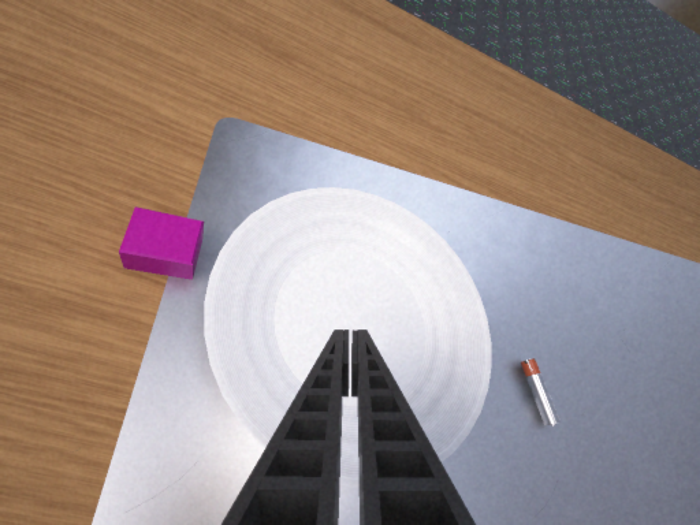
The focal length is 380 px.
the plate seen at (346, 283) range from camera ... 25 cm
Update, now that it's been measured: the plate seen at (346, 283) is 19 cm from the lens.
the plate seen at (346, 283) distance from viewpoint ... 19 cm
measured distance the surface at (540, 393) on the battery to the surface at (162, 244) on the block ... 20 cm
